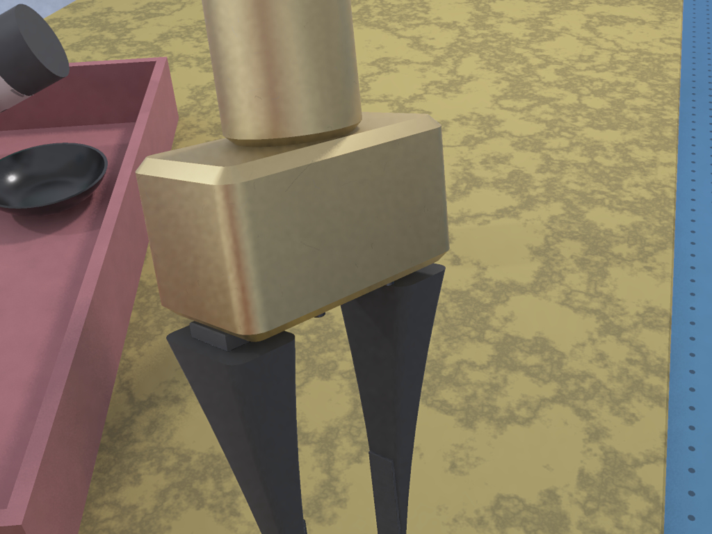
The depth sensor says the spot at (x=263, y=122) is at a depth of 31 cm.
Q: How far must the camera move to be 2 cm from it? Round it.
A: That comes to 29 cm.
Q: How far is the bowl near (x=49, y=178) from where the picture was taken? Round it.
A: 101 cm.
